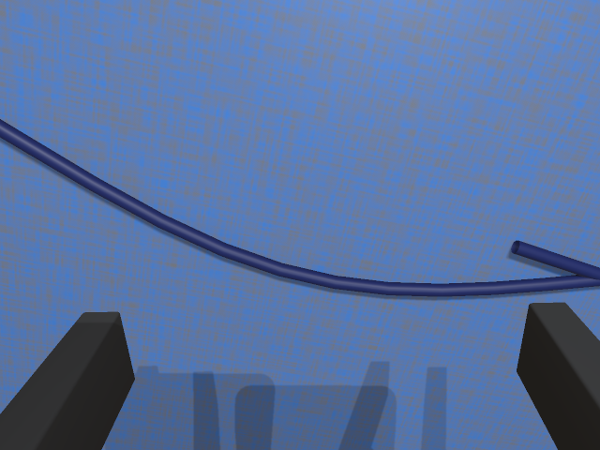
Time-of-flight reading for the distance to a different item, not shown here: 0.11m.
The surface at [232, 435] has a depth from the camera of 0.22m.
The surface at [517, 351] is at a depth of 0.2m.
